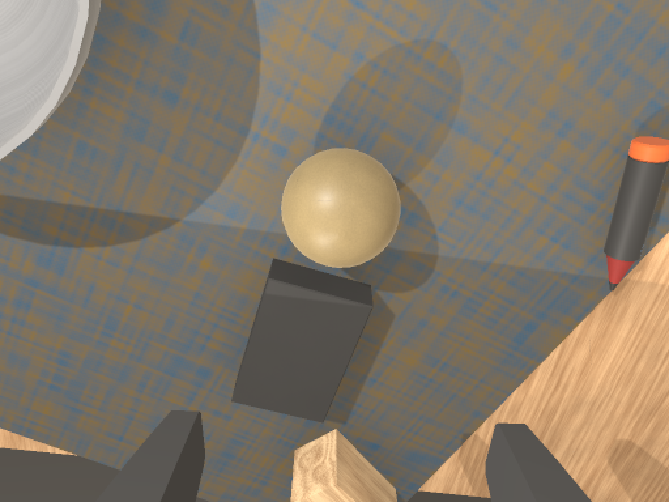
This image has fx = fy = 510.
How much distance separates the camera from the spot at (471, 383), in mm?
334 mm

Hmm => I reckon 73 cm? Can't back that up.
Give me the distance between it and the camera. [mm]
334 mm

